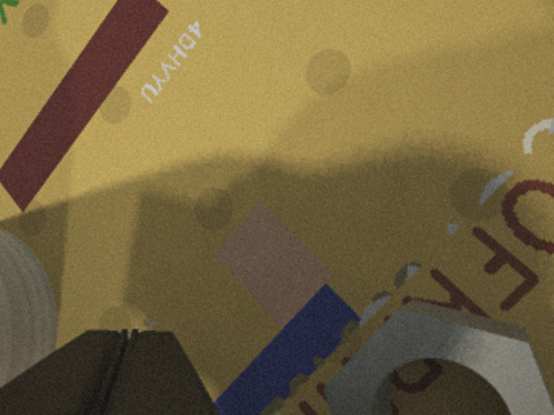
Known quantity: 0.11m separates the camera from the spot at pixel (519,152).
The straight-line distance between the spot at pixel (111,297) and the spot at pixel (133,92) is 0.054m.
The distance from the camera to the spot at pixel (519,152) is 0.11m.
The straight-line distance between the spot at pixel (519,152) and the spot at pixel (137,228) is 0.089m.
